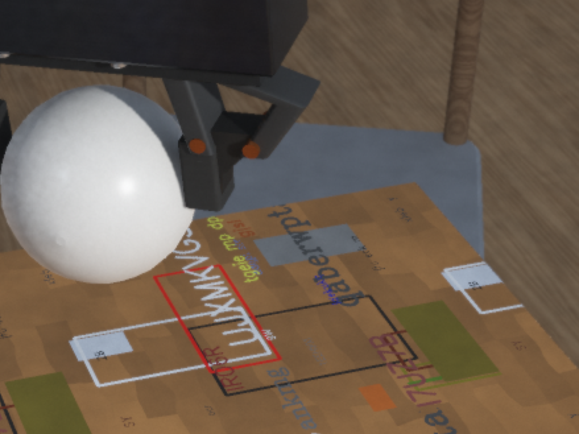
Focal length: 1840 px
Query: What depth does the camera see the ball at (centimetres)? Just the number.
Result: 49.8
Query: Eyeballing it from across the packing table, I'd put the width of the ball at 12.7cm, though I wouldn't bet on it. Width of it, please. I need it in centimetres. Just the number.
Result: 5.1
